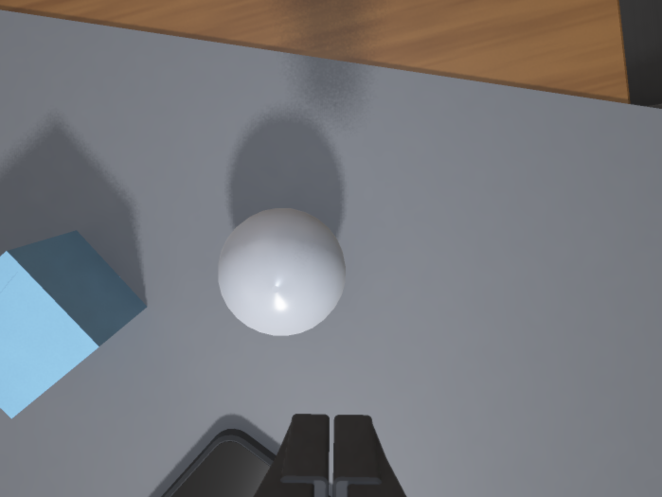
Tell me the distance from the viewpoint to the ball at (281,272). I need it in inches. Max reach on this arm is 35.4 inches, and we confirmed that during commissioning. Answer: Roughly 6 inches.
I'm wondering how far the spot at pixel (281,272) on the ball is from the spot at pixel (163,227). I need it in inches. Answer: Approximately 2.8 inches.
